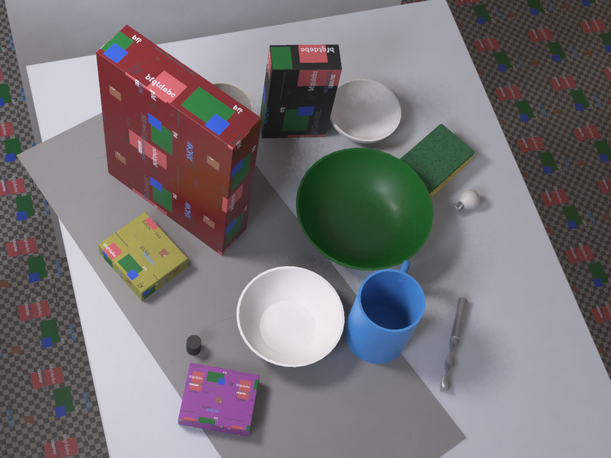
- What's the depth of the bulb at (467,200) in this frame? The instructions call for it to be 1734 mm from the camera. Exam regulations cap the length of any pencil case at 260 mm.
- about 1402 mm
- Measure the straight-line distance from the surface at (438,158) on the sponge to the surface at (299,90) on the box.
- about 220 mm
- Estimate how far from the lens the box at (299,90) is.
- about 1339 mm
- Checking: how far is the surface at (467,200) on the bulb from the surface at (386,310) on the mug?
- about 193 mm
